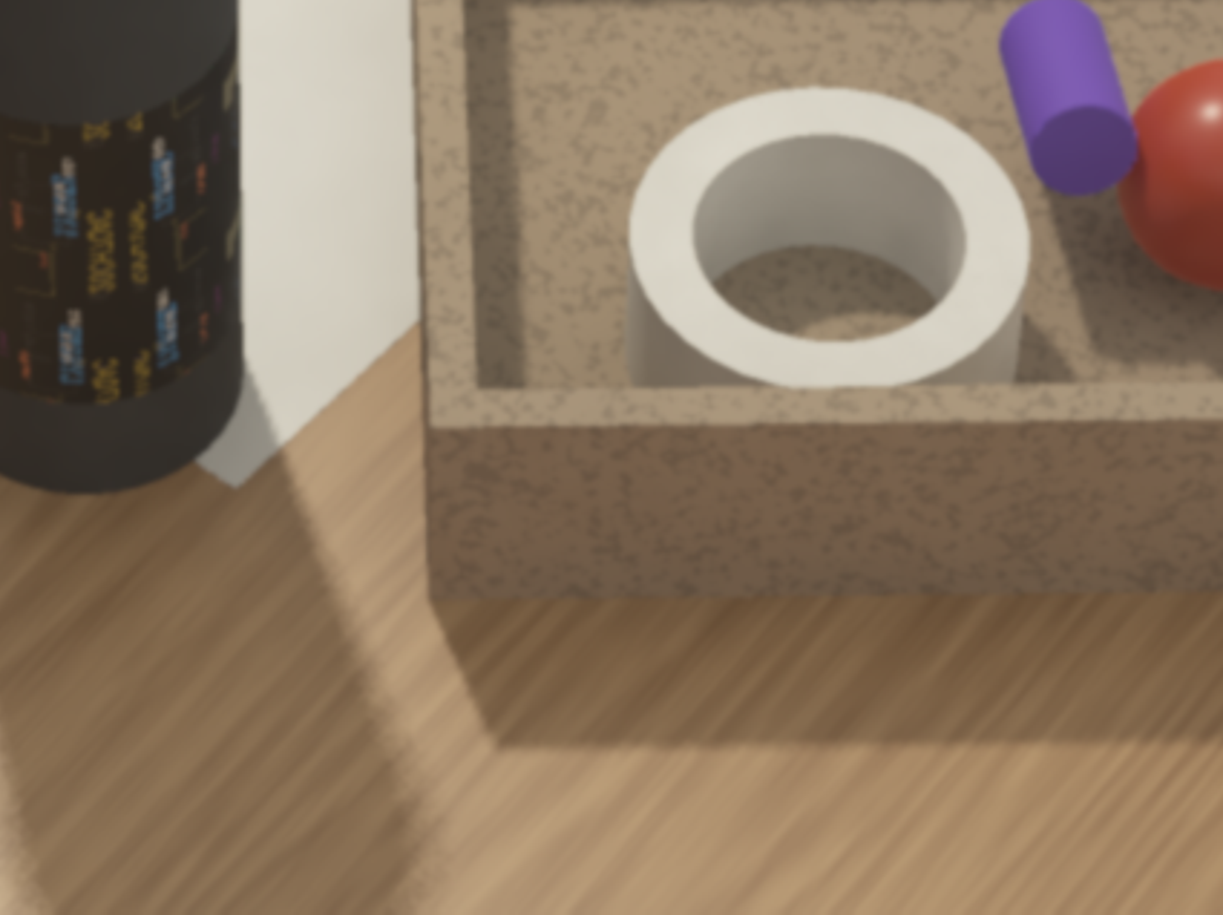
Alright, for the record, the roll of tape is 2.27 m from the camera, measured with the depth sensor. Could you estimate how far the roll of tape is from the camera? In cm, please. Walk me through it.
Distance from the camera ≈ 227.0 cm, as given
No estimate is needed, so the answer is 227.0 cm.
